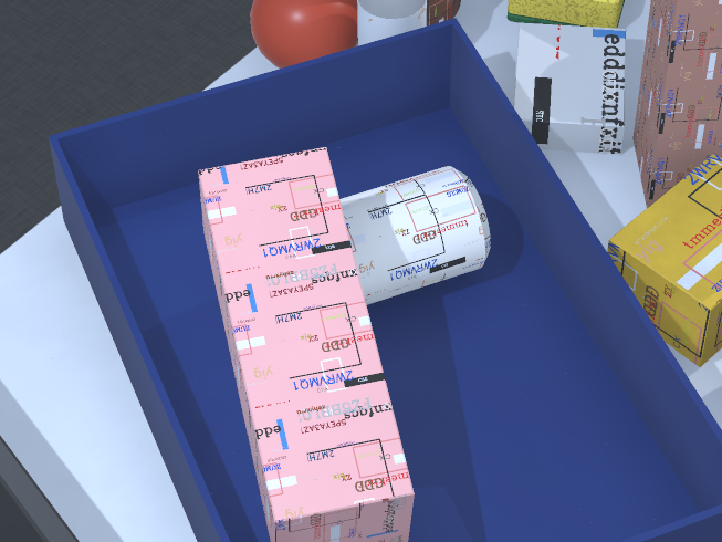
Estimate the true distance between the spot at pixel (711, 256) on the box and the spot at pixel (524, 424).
14.2 centimetres
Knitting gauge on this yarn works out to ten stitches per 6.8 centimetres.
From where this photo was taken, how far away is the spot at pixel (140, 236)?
122.8 centimetres
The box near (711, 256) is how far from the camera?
114.6 centimetres
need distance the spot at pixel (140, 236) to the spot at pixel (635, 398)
31.5 centimetres
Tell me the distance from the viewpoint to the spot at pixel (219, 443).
112.9 centimetres
